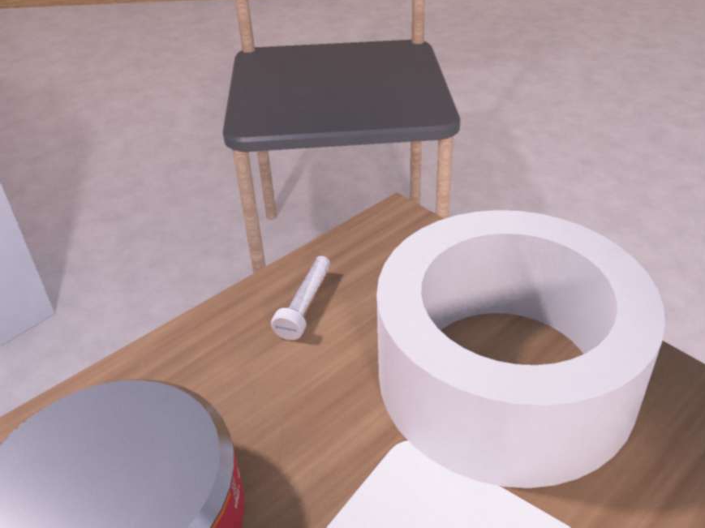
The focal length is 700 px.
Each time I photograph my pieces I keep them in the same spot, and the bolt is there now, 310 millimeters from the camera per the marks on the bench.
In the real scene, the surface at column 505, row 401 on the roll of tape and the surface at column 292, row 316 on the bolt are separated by 115 millimeters, point to point.
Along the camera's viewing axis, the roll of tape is 230 millimeters out.
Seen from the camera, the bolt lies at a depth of 310 millimeters.
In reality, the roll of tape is 102 millimeters wide.
